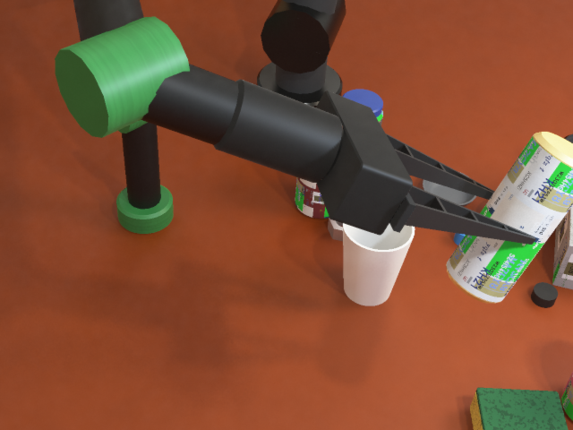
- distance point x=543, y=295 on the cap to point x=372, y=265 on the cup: 245 mm
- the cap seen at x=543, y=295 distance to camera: 1060 mm
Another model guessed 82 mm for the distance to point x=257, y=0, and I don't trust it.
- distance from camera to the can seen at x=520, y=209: 607 mm
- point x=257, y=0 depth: 1610 mm
